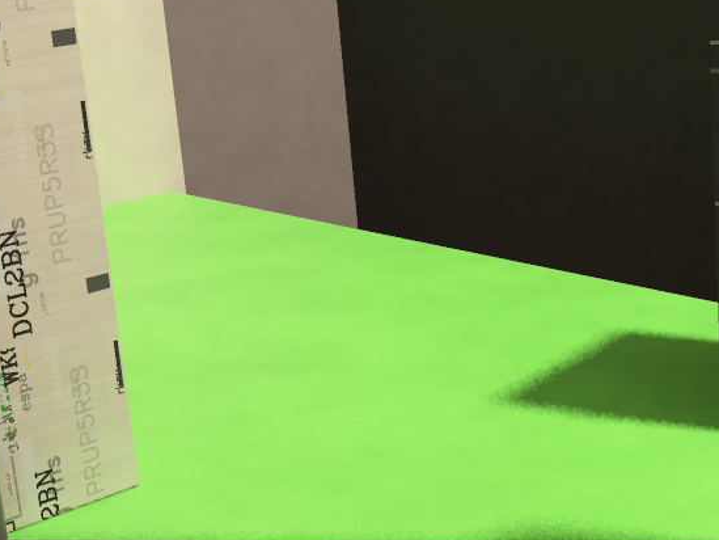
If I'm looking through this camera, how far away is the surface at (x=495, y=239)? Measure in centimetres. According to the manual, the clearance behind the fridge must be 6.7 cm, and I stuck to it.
105.8 cm.
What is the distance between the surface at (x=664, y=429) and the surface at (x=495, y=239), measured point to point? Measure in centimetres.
53 cm.
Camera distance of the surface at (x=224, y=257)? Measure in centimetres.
84.9 cm.
